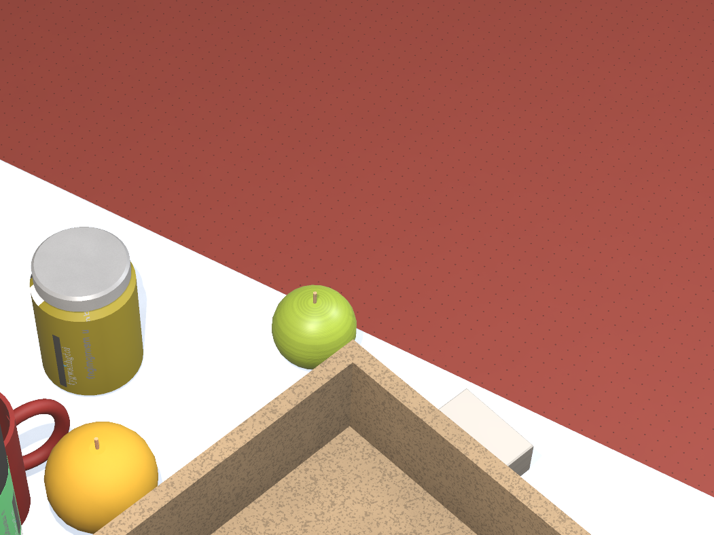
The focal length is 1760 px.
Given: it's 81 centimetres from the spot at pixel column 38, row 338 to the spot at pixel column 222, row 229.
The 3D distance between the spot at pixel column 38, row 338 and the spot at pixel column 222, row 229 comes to 81 centimetres.
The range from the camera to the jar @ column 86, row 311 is 100 centimetres.
